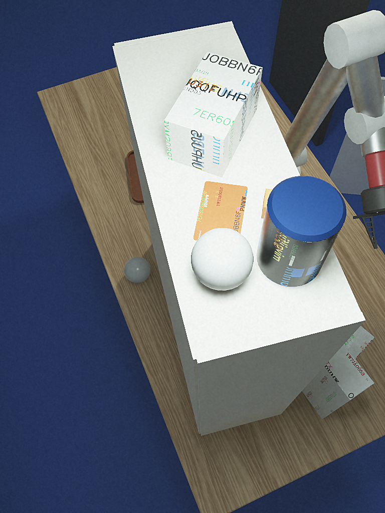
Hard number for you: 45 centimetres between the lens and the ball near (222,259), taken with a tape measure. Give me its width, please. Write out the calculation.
Depth = 45.0 cm (as stated)
Edges: (191, 259), (253, 259)
Apparent span = 253 - 191 = 62 px
Focal length: about 470 px
Actual span = depth * apparent span / focal length = 45.0 * 62 / 470 = 5.9 cm
